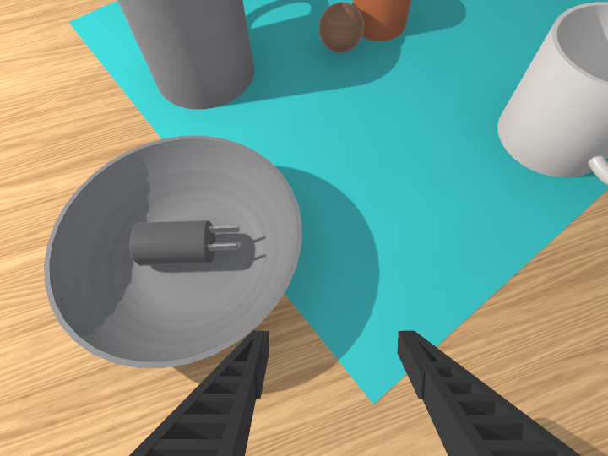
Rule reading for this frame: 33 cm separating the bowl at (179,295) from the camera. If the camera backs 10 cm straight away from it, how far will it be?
43 cm
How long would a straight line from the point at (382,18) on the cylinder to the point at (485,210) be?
approx. 25.3 cm
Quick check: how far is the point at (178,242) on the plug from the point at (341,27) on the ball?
approx. 29.3 cm
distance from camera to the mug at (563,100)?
approx. 31.7 cm
